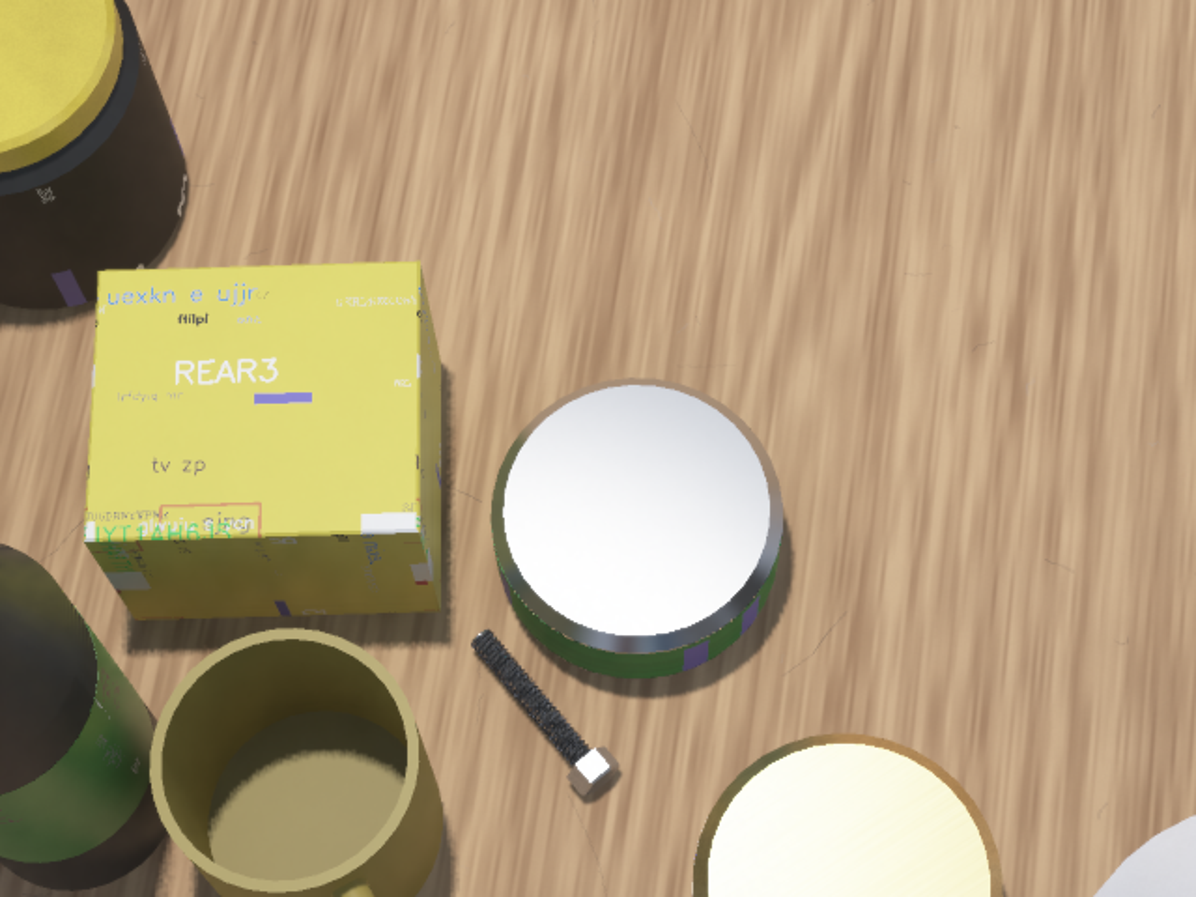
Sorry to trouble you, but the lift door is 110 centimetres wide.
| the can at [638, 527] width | 8 centimetres |
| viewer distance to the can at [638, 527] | 71 centimetres |
